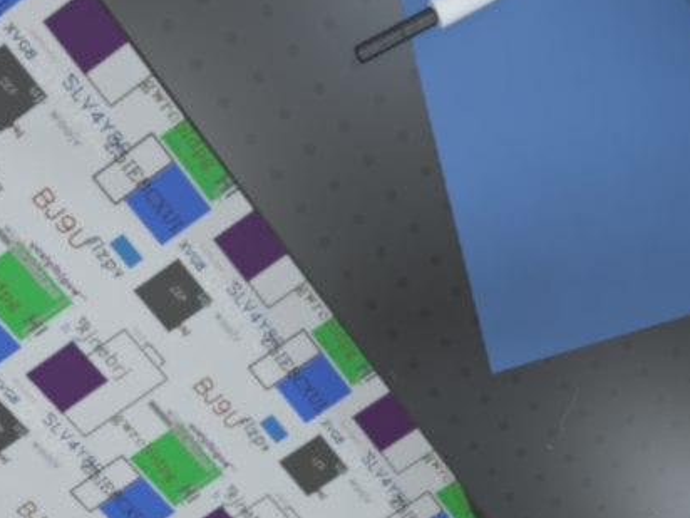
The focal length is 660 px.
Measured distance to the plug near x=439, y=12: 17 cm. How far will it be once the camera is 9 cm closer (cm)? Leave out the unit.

8

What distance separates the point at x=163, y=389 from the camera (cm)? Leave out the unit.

83.4

